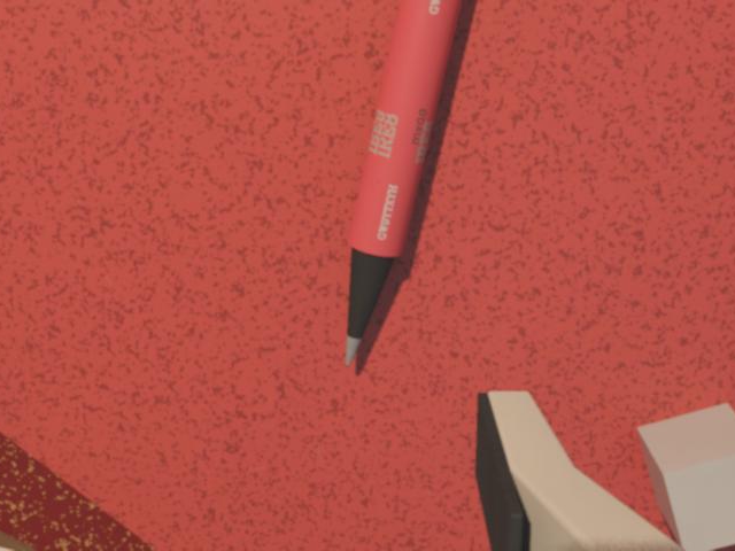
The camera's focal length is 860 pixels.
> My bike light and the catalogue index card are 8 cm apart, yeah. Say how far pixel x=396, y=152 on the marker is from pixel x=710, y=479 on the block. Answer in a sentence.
Taking depth into account, pixel x=396, y=152 on the marker and pixel x=710, y=479 on the block are 14 cm apart.
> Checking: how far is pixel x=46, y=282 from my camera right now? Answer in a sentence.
The camera depth at pixel x=46, y=282 is 29 cm.
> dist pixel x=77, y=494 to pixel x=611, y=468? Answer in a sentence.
The distance from pixel x=77, y=494 to pixel x=611, y=468 is 19 cm.
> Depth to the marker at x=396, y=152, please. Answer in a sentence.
The z-distance from the camera to the marker at x=396, y=152 is 25 cm.
